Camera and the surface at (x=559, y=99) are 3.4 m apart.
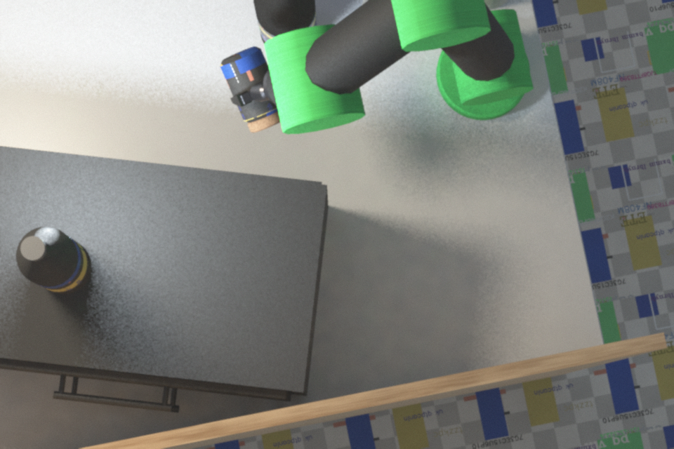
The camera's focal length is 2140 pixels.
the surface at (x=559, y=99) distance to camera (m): 3.4
